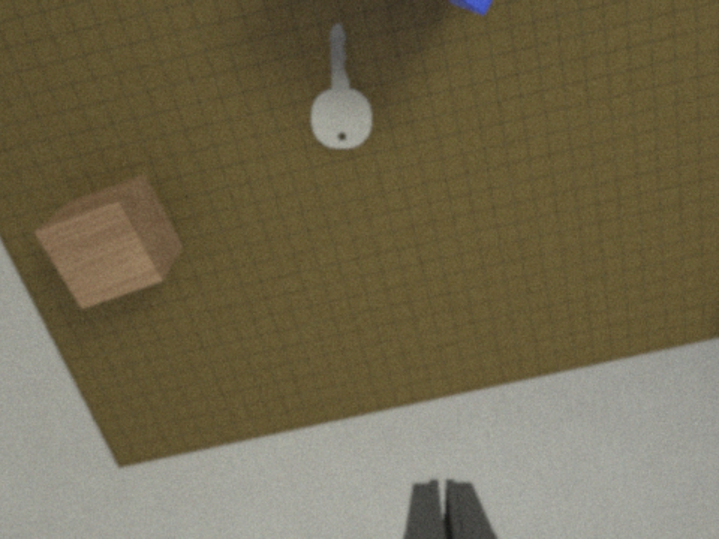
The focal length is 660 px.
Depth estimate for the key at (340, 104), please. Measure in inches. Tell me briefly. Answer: The depth of the key at (340, 104) is 11.9 in.
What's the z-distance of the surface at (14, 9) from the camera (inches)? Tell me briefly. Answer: Measured from the camera, the surface at (14, 9) is 11.3 in away.
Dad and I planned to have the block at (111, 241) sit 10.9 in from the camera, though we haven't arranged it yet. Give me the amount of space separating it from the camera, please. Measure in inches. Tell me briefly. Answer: The camera is separated from the block at (111, 241) by 11.4 in.
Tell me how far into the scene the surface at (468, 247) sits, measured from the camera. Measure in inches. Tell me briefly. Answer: The camera is separated from the surface at (468, 247) by 13.3 in.
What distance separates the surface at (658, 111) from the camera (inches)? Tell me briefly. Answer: The camera is separated from the surface at (658, 111) by 12.2 in.
